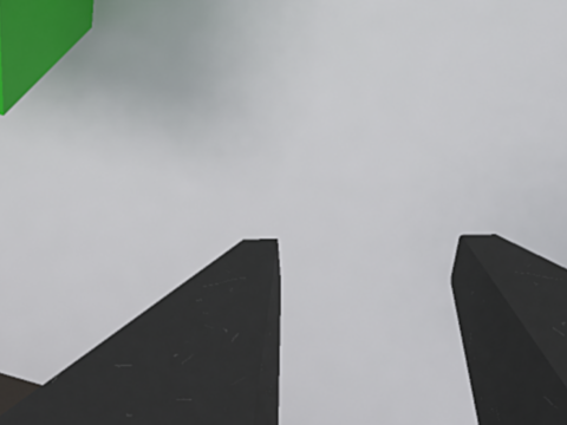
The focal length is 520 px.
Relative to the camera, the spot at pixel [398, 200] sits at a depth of 11.6 inches.
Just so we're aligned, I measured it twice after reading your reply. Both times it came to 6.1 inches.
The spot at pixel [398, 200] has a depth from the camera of 6.1 inches.
